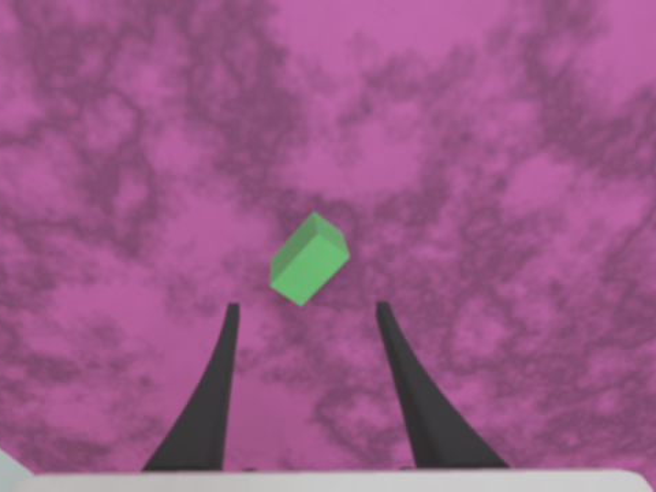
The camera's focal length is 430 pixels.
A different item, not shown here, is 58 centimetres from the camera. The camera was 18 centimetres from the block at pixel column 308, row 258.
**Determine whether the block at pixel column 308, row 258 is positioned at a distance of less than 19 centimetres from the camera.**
yes

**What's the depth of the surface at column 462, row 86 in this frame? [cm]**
17.7

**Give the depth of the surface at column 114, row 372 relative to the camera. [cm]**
22.8

